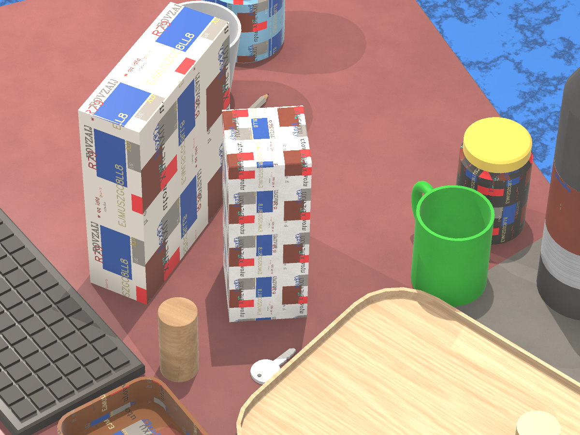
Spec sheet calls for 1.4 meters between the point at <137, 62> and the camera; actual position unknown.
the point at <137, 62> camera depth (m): 1.87
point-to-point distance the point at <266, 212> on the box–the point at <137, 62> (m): 0.17
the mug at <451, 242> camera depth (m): 1.9
